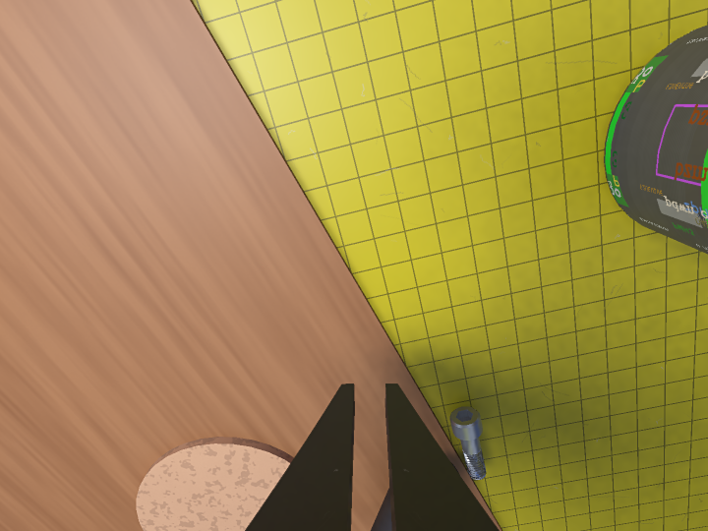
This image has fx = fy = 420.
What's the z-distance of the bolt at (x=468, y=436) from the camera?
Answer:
That's 6.7 in.
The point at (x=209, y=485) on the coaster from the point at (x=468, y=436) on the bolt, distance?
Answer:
roughly 4.5 in
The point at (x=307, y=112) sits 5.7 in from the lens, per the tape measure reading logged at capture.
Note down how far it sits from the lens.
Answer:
Using the given value, 5.7 in.
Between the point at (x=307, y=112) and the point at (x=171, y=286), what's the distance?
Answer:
I get 3.3 in.
